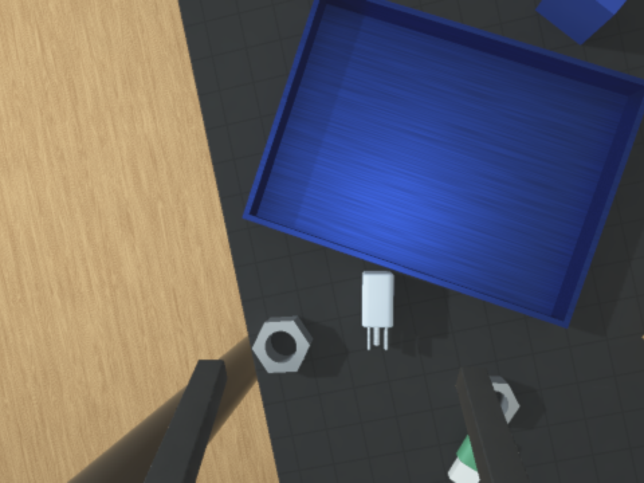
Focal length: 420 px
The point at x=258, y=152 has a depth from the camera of 343 millimeters.
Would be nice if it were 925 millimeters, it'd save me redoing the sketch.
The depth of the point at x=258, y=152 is 343 millimeters.
